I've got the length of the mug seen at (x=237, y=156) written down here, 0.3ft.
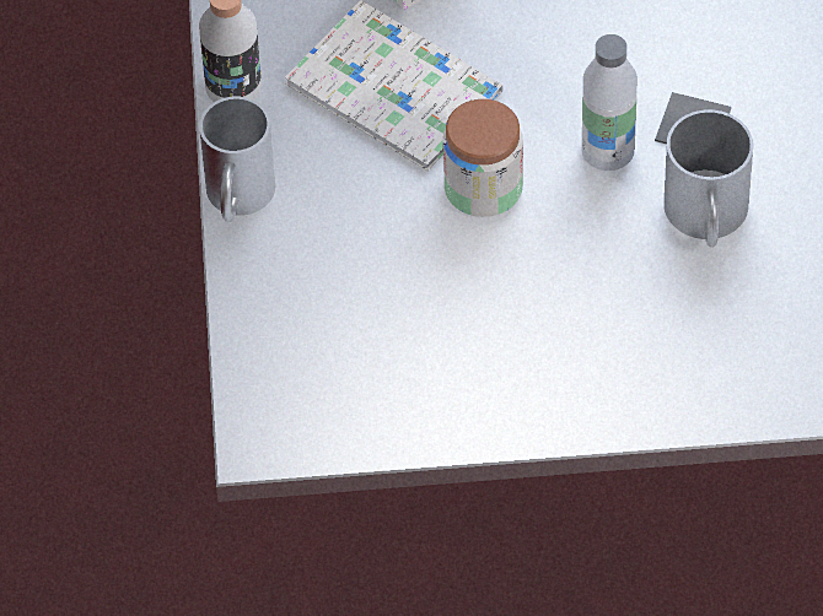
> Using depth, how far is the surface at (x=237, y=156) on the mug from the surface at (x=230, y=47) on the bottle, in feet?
0.3ft
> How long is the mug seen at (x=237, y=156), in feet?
0.3ft
